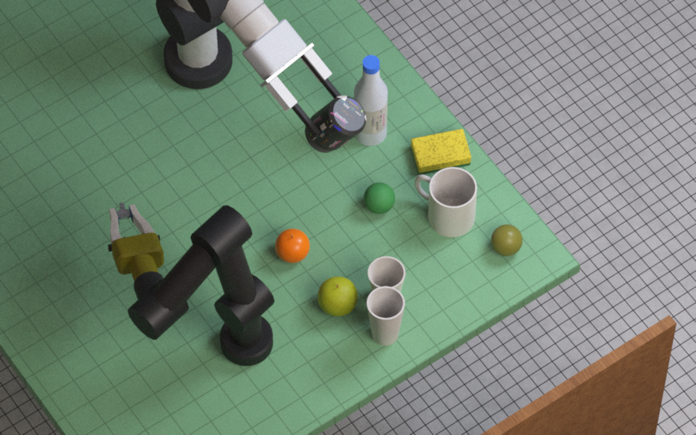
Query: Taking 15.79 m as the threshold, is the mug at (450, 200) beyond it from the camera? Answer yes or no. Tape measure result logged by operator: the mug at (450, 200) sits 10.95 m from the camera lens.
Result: No.
